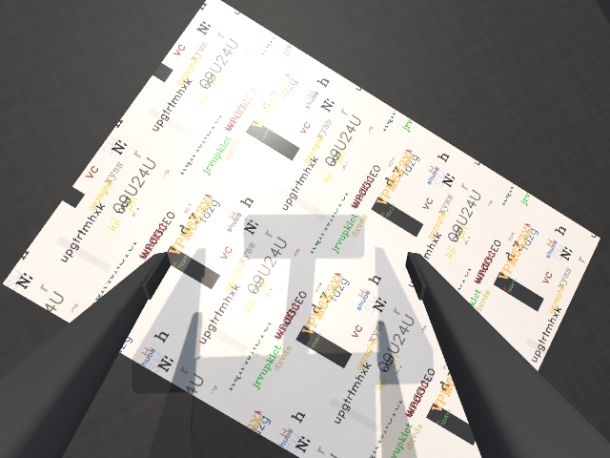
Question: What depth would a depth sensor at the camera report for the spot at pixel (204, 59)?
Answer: 199 mm

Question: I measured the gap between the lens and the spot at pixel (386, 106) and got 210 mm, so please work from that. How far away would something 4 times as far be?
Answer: 840 mm

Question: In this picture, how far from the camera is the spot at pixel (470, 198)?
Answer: 209 mm

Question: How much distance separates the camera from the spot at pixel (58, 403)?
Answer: 79 mm

